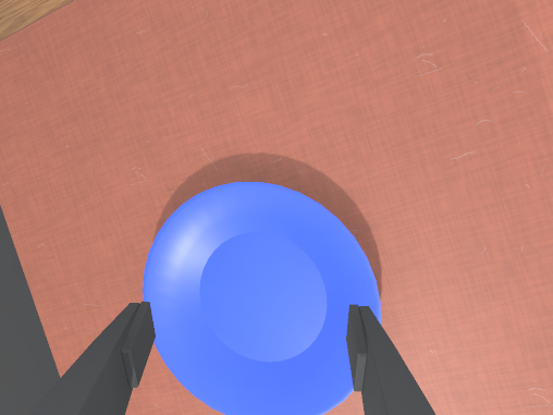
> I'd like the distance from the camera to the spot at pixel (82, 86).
320 mm
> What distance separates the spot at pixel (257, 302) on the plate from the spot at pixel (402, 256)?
99 mm
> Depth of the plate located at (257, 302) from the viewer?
301 mm
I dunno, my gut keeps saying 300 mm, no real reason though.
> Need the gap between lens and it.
301 mm
